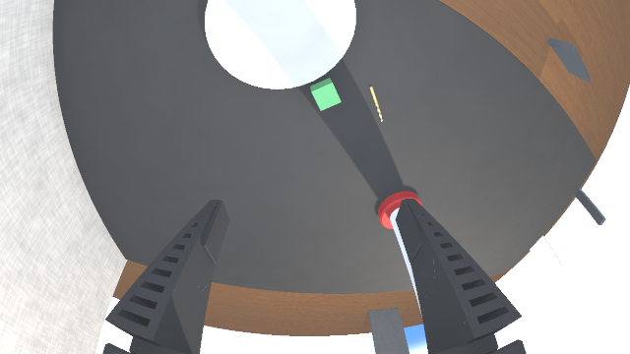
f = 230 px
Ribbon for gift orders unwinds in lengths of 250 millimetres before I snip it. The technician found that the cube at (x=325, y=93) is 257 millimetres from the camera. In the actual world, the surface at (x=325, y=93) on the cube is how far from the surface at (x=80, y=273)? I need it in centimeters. 68.3 cm
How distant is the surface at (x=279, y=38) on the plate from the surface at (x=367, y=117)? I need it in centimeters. 16.2 cm
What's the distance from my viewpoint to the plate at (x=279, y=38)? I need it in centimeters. 23.2 cm
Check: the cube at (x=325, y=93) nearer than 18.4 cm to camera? no
